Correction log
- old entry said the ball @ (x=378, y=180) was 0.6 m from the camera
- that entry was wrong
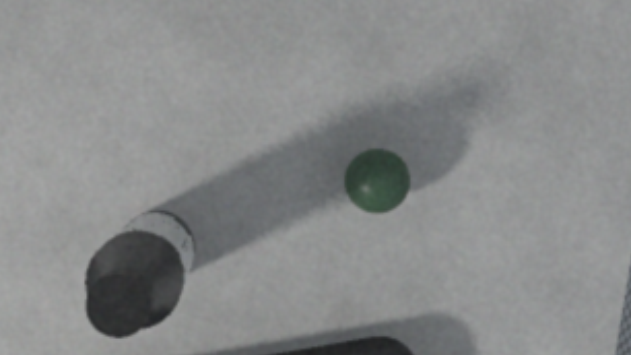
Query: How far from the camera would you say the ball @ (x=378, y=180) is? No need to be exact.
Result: Around 0.42 m.
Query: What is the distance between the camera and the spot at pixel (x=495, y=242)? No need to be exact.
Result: The spot at pixel (x=495, y=242) sits about 0.48 m away.
